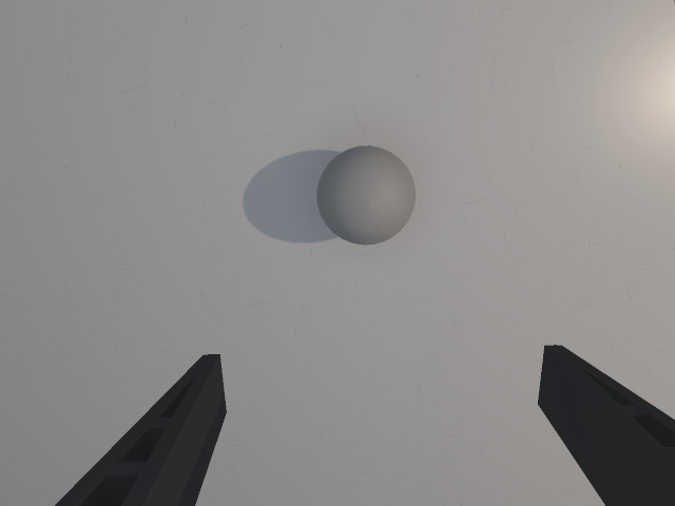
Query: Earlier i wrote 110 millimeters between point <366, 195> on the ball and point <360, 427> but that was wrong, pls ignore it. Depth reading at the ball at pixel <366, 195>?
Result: 272 millimeters.
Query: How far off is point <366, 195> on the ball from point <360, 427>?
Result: 219 millimeters.
